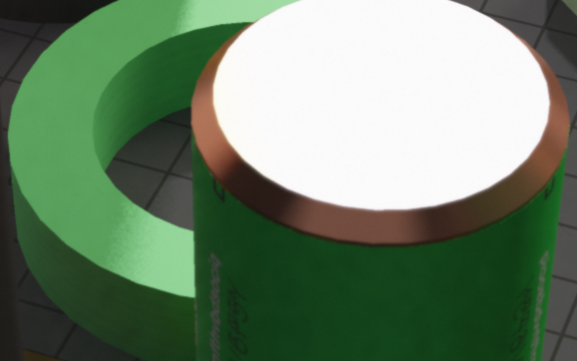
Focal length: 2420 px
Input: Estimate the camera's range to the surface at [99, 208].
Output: 0.54 meters.
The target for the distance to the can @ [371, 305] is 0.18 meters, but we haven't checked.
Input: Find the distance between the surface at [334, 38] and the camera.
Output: 0.431 meters.
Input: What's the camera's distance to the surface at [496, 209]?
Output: 0.403 meters.
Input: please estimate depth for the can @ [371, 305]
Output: 0.408 meters.
